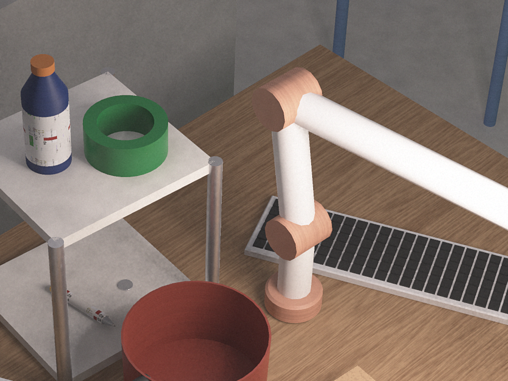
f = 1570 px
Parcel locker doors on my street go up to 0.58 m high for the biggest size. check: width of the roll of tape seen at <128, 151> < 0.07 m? No.
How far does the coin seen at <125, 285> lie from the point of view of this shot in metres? 2.29 m.
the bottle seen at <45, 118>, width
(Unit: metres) 0.06 m.
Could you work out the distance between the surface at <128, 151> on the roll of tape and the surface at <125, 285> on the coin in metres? 0.31 m.
